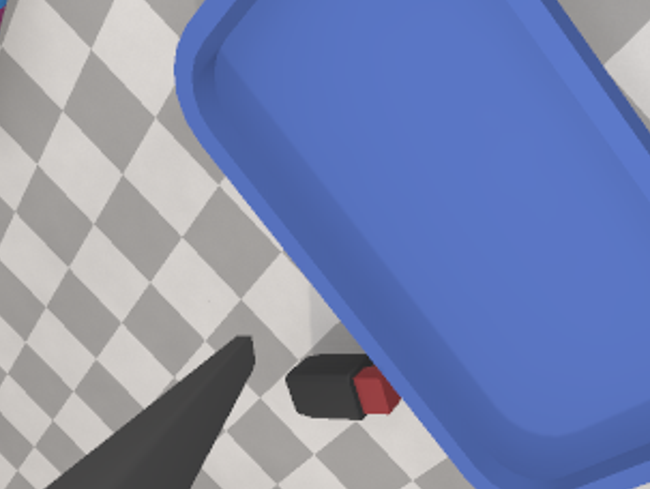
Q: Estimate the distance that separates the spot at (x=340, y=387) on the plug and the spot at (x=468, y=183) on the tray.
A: 0.086 meters
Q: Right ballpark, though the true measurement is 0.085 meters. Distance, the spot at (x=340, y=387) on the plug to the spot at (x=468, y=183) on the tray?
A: 0.085 meters
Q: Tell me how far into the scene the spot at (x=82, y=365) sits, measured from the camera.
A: 0.341 meters
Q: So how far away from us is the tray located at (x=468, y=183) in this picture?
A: 0.19 meters
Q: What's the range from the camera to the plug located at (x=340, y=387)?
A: 0.23 meters
